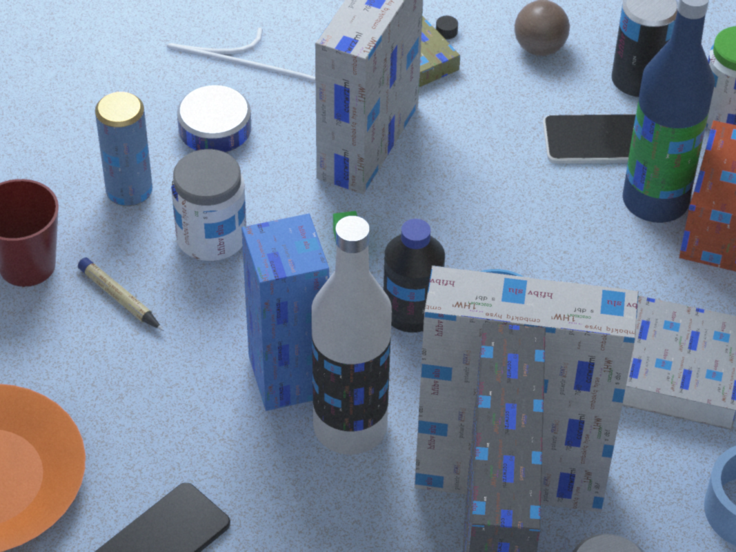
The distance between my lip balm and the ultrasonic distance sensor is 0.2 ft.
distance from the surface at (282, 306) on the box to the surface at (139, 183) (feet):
1.2
